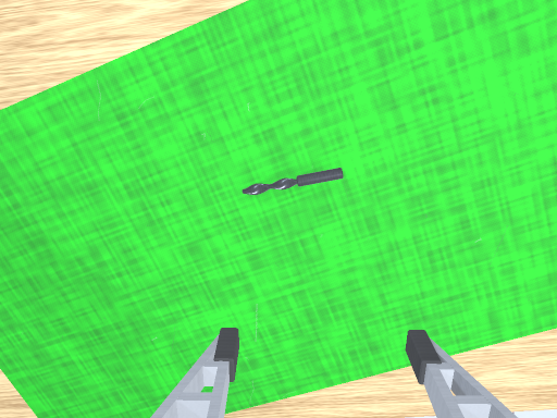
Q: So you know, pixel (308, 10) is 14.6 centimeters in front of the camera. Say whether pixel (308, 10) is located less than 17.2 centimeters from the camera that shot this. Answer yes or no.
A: yes
